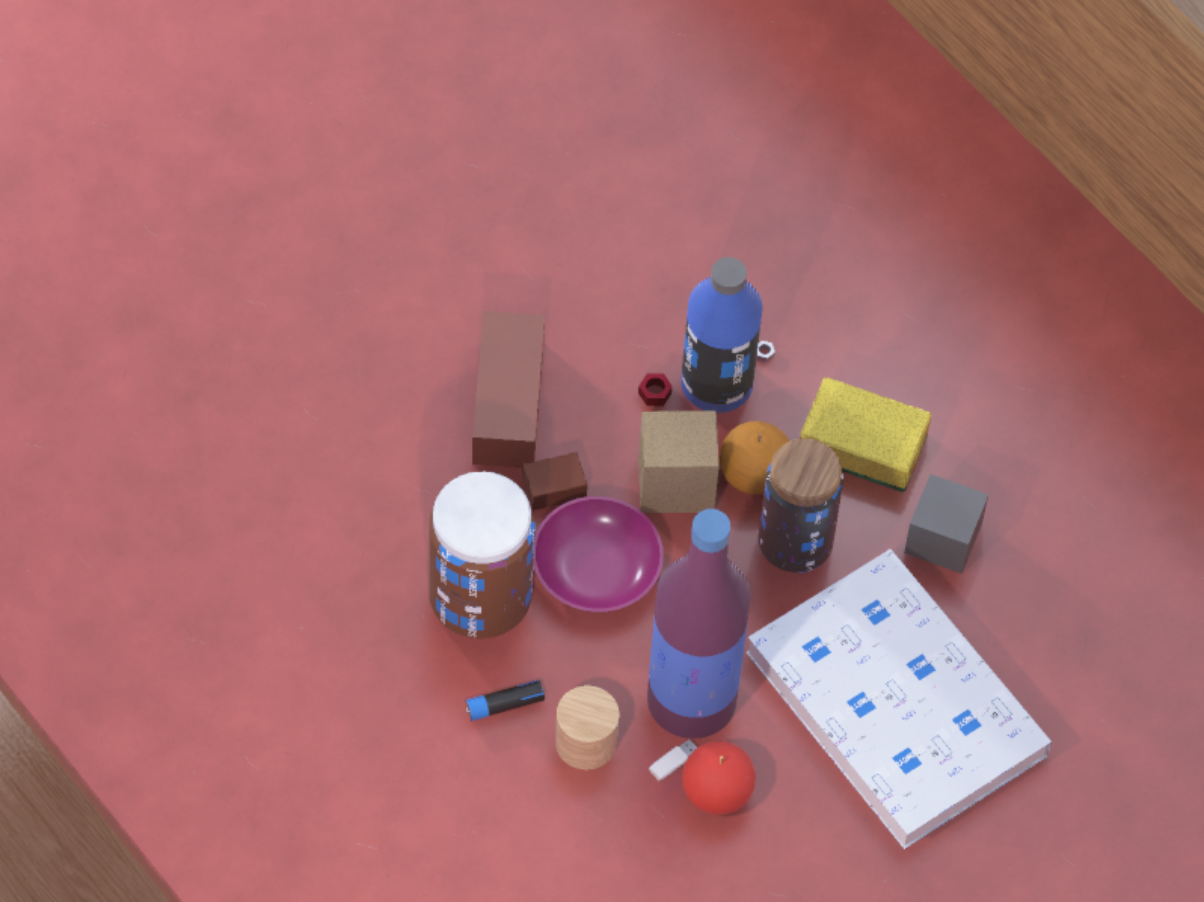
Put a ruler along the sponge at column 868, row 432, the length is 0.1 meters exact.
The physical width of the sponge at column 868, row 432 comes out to 0.07 meters.
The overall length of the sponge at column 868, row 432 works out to 0.1 meters.
